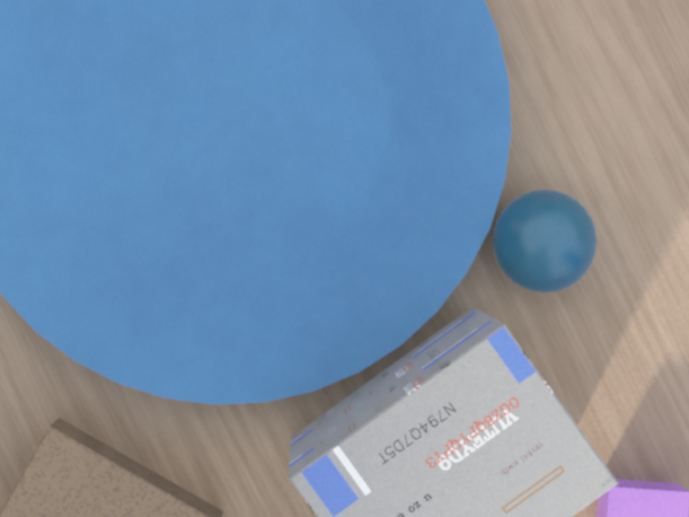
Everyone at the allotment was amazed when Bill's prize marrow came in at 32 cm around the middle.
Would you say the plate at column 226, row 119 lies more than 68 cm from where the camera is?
Yep.

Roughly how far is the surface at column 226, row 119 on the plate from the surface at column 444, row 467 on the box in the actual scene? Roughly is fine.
22 cm.

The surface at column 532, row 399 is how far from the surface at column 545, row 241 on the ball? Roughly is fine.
13 cm.

